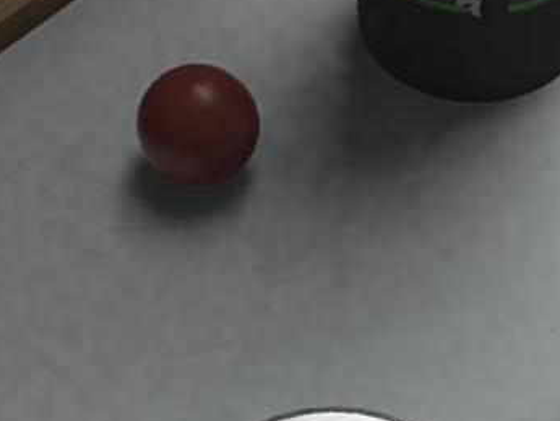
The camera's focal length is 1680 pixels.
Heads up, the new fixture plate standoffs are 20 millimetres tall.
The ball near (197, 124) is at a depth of 484 millimetres.
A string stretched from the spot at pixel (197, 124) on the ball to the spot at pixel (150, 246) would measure 41 millimetres.
